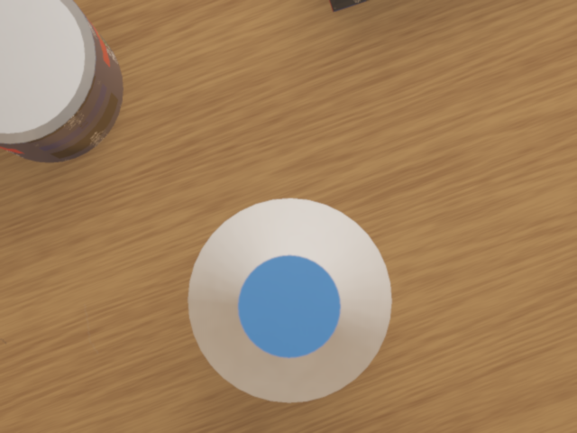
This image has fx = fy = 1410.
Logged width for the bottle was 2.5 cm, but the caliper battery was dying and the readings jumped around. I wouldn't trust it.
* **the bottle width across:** 7.5 cm
